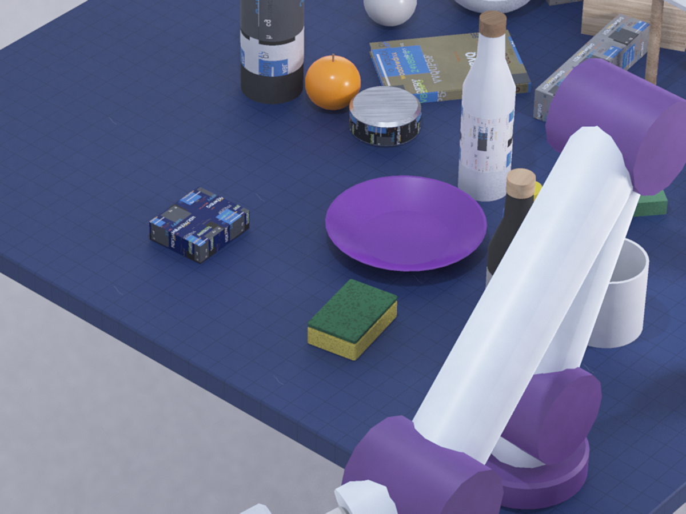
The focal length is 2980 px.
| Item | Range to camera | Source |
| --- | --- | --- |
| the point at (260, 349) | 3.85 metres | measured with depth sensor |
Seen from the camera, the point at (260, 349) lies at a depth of 3.85 metres.
